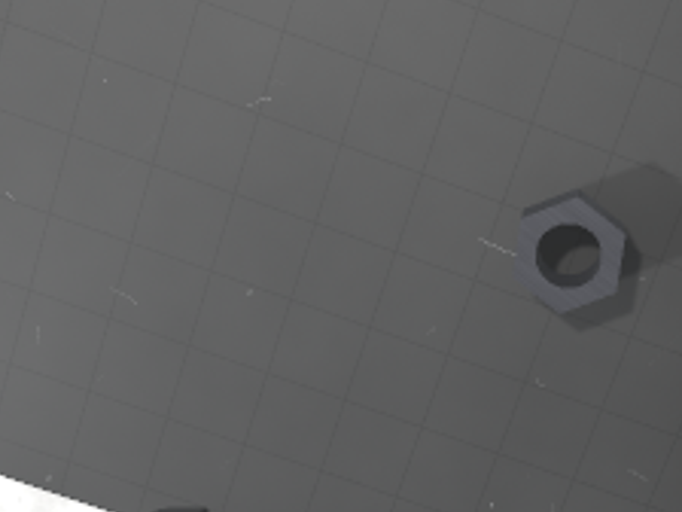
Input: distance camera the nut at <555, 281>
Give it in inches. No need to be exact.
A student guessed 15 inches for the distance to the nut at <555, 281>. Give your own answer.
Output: 11
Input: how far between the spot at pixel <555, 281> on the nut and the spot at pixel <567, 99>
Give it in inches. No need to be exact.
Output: 2
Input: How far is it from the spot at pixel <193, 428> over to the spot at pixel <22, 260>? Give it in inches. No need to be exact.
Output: 3
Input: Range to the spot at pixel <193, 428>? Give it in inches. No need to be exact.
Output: 13
